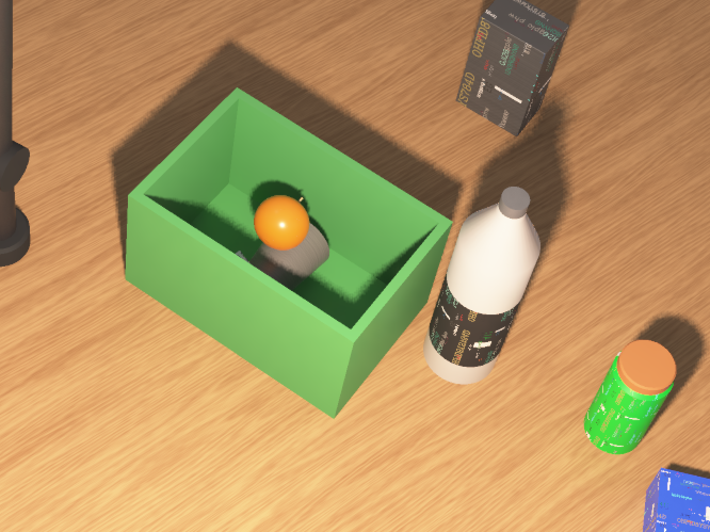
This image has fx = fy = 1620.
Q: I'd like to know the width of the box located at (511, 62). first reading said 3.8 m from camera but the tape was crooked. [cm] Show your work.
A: Distance from the camera ≈ 205.4 cm
Endpoints: (472, 48), (550, 77)
Size in pixels = √((550 − 472)² + (77 − 48)²) = 83 px
Real size = distance from the camera × size in pixels / focal length = 205.4 × 83 / 1620 = 10.5 cm
